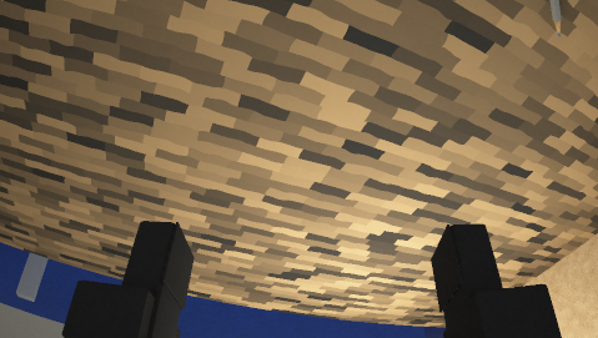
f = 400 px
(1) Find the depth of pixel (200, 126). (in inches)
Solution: 17.1
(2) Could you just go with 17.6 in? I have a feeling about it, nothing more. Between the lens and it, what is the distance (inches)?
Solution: 17.1
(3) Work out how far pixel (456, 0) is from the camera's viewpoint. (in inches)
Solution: 12.5
